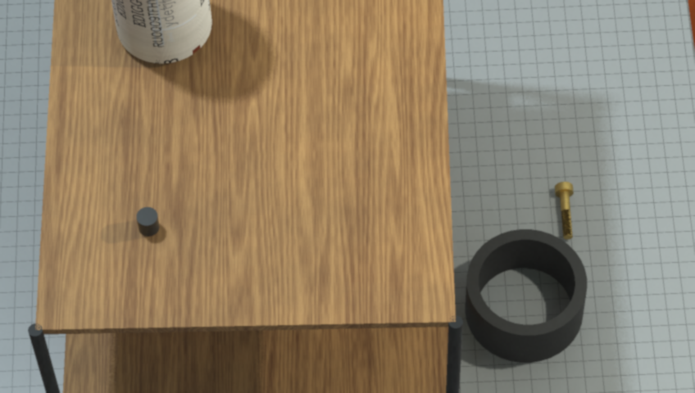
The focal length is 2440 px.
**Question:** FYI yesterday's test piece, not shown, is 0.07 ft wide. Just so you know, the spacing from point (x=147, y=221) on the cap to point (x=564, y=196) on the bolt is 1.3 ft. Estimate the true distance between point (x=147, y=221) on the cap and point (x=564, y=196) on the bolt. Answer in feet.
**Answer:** Based on your figure, 1.3 ft.

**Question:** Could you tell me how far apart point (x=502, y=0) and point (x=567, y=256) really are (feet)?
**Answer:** 0.8 ft

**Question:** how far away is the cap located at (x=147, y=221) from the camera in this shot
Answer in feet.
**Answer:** 4.6 ft.

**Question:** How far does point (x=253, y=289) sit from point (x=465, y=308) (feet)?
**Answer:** It comes to 1 ft.

